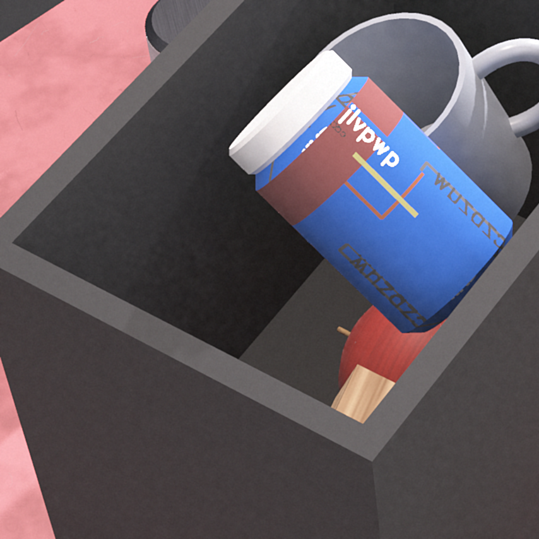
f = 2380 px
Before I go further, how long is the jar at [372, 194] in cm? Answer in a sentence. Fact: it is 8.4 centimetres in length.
I'll go with the given 8.4 centimetres.

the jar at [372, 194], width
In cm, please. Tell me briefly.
4.9 centimetres

